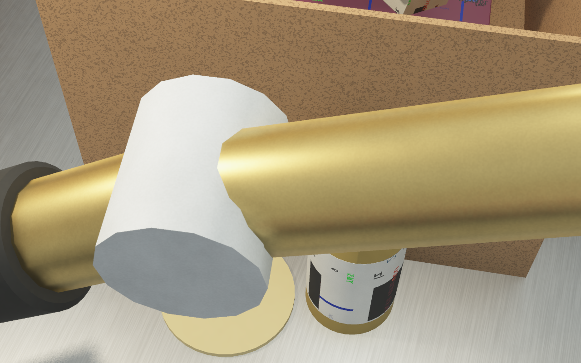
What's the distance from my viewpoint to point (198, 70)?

Approximately 480 mm.

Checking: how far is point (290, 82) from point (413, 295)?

Approximately 190 mm.

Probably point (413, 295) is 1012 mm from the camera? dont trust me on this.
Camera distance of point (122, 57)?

Approximately 483 mm.

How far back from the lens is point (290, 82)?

Approximately 476 mm.

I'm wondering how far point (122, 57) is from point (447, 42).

Approximately 177 mm.

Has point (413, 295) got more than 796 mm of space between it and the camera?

No.

